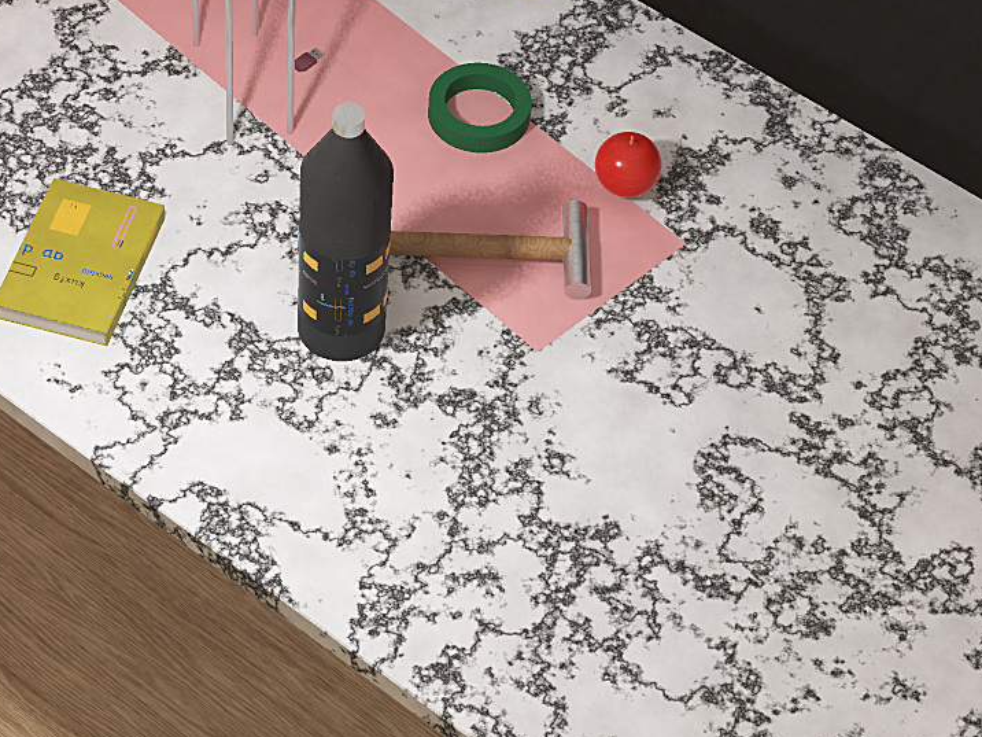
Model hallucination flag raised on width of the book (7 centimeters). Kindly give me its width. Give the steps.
Distance ≈ 291.1 cm
Endpoints: (25, 237), (134, 286)
Size in the image = sqrt((134 - 25)^2 + (286 - 237)^2) = 120 px
Focal length ≈ 2890 px
Real size = distance * size in the image / focal length = 291.1 * 120 / 2890 = 12.1 cm
